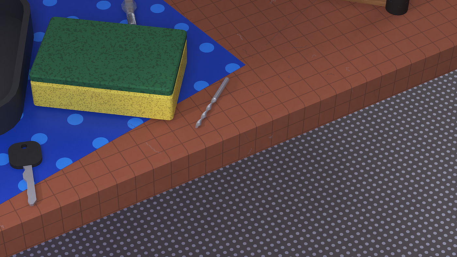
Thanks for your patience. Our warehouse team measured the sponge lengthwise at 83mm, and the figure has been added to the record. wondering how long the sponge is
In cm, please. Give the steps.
True size: about 8.3 cm (as stated)
There's nothing to calculate: the length is 8.3 cm.
